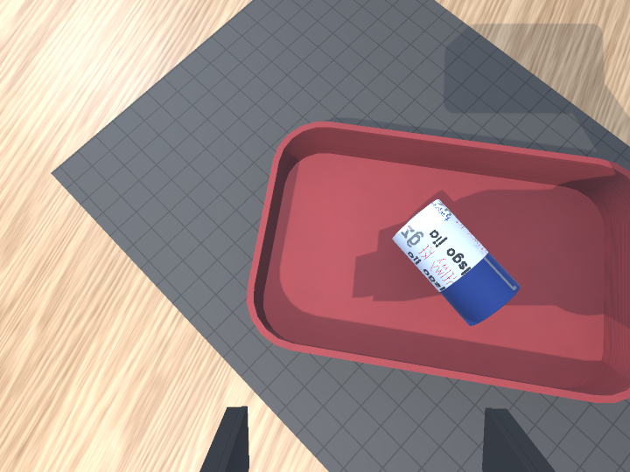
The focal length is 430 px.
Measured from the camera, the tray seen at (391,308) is 24.2 cm away.
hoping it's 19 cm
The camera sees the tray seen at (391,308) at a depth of 24.2 cm.
